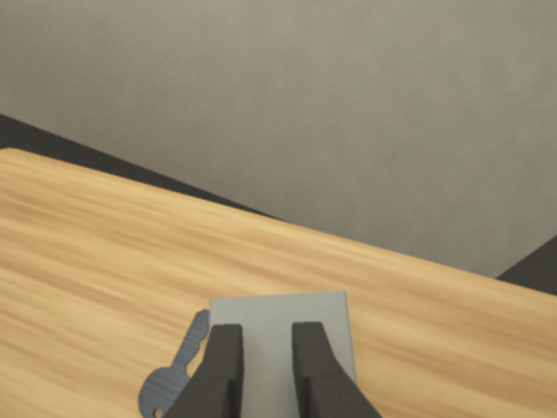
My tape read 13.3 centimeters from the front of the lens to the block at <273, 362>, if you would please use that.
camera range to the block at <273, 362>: 13.3 centimeters
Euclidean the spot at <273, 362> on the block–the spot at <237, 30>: 59.3 centimeters
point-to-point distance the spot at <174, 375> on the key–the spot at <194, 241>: 6.7 centimeters
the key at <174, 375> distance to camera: 17.7 centimeters
